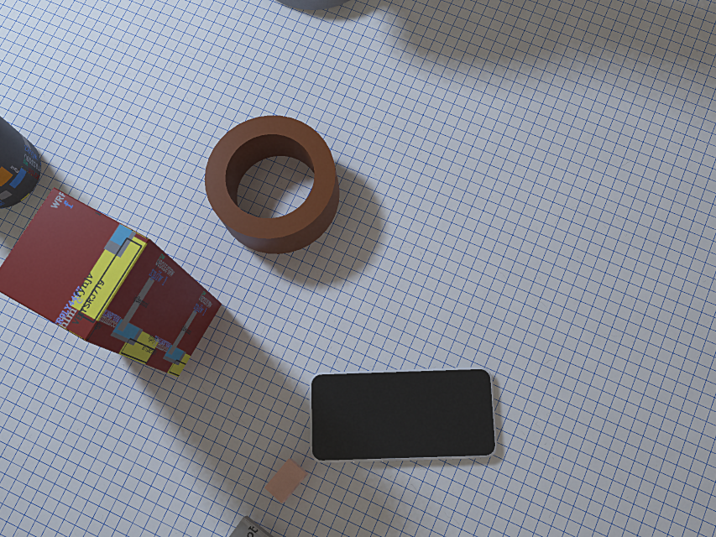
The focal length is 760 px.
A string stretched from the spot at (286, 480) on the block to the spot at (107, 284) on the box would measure 235 millimetres.
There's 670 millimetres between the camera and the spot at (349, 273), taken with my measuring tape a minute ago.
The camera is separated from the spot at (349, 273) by 670 millimetres.
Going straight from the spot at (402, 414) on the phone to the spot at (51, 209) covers 317 millimetres.
